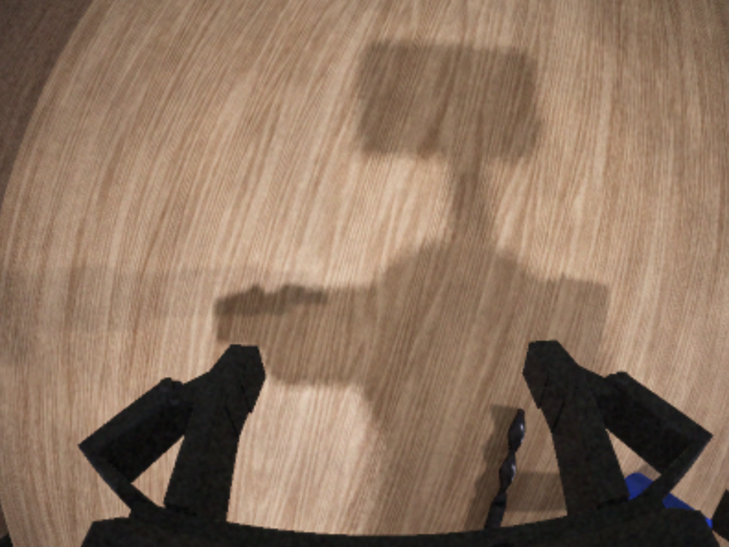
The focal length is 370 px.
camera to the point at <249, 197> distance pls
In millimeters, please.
164
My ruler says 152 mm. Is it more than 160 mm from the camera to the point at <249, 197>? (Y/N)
N
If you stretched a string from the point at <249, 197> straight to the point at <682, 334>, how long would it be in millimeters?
234
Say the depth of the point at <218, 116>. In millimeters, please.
153
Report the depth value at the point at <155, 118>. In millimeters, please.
154
